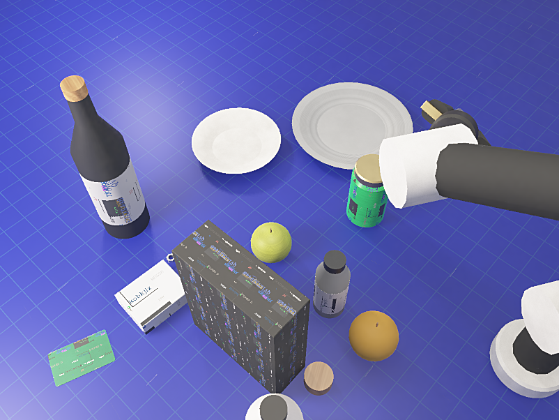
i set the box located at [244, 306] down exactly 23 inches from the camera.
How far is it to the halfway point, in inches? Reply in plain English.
Going by the figure you gave, it's 11.5 inches.
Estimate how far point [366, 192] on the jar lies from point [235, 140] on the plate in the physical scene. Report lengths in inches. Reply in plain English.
11.3 inches
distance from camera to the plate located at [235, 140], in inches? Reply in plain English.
Depth: 38.7 inches.
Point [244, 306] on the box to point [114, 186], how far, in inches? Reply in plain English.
Straight line: 11.6 inches.
